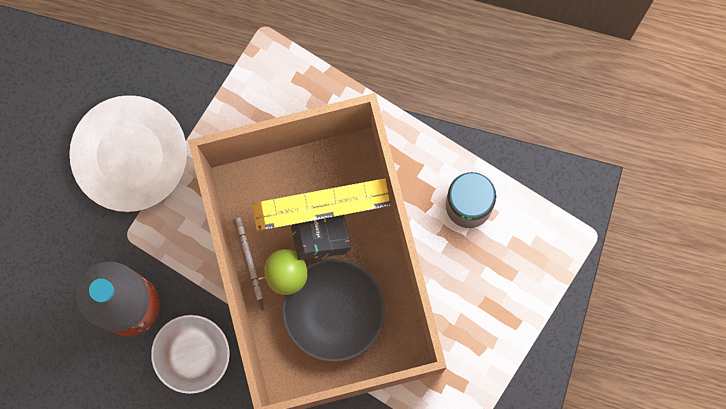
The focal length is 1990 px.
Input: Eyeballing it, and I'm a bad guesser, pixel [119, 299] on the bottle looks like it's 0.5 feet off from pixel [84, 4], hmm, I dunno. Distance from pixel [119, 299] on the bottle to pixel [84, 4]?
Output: 3.8 feet
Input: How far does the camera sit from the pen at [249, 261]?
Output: 9.4 feet
